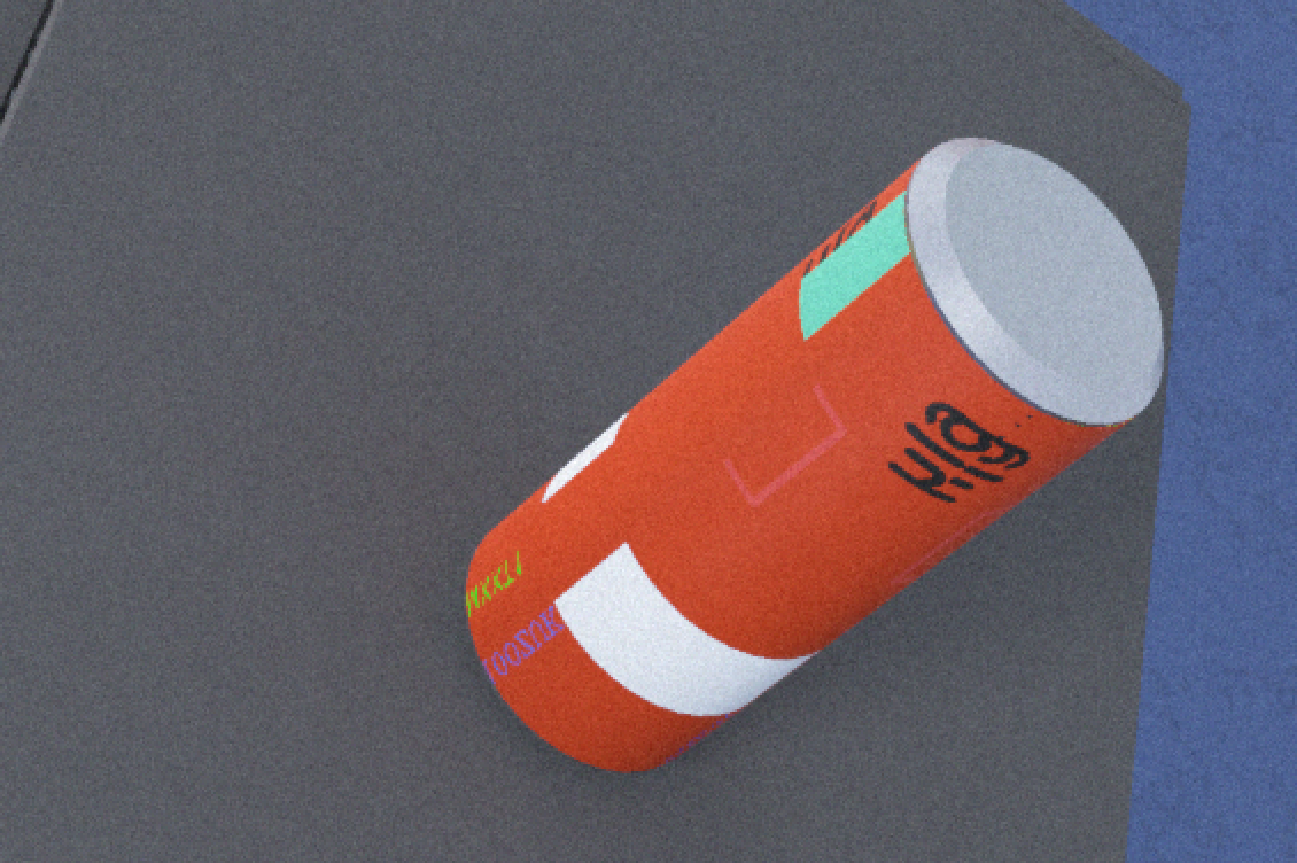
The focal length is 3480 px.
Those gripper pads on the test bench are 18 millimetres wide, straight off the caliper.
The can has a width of 52 millimetres.
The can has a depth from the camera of 553 millimetres.
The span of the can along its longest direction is 138 millimetres.
